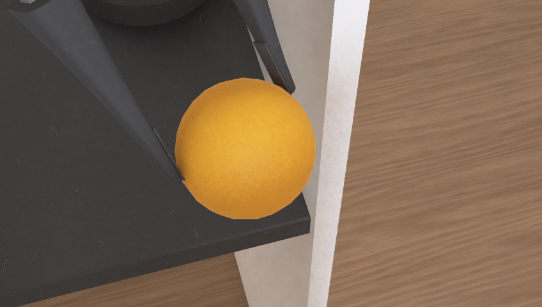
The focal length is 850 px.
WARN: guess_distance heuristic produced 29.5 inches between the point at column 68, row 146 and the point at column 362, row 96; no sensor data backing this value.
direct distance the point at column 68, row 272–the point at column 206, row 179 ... 10.6 inches
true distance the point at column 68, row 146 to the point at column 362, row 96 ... 48.3 inches
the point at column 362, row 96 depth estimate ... 74.1 inches
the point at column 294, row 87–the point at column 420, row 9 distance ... 63.2 inches
